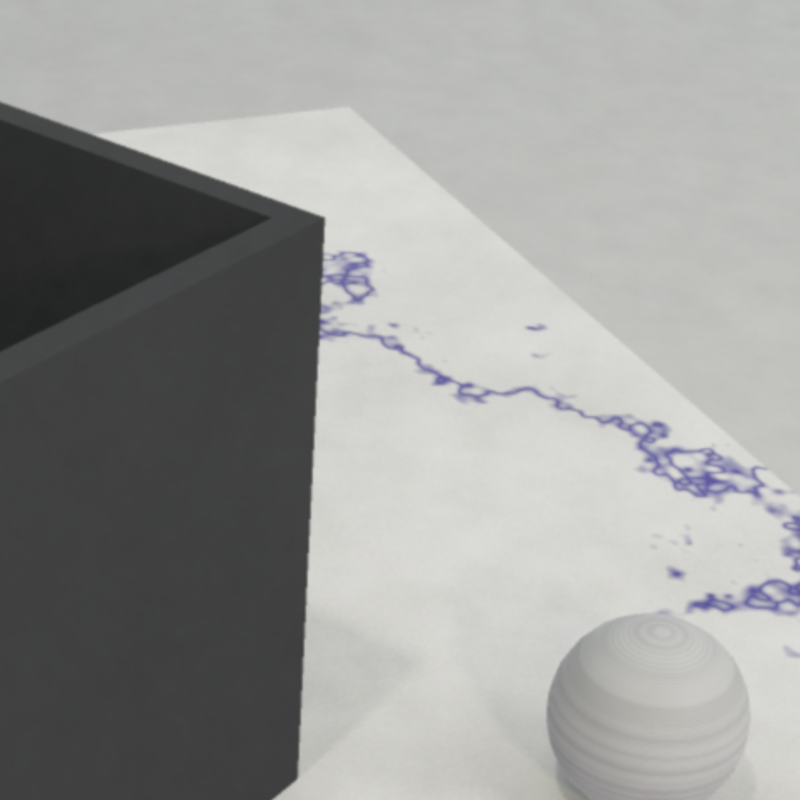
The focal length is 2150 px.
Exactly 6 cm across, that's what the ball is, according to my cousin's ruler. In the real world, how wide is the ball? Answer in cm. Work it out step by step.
Physical size ~ 6.0 cm (given)
There's nothing to calculate: the width is 6.0 cm.
